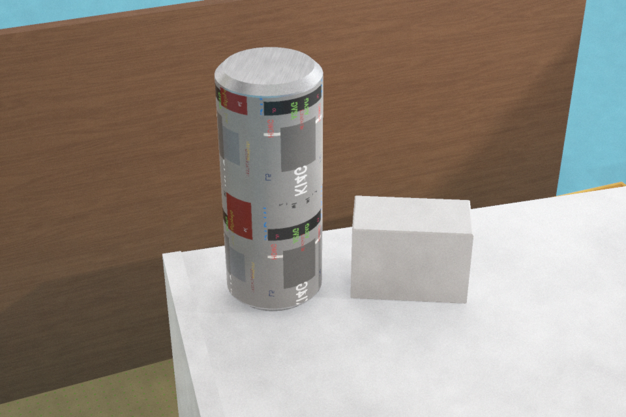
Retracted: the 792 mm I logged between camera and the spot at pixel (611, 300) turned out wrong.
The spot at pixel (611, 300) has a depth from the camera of 532 mm.
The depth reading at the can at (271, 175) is 474 mm.
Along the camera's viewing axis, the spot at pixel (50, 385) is 1459 mm out.
